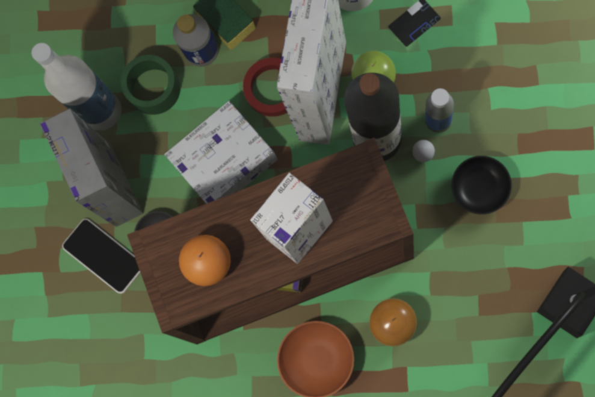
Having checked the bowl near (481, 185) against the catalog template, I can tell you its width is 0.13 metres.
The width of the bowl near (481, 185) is 0.13 metres.
